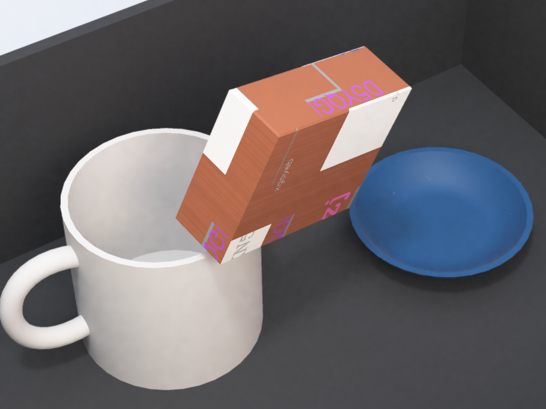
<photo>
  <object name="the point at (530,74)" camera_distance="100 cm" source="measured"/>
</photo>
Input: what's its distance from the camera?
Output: 100 cm
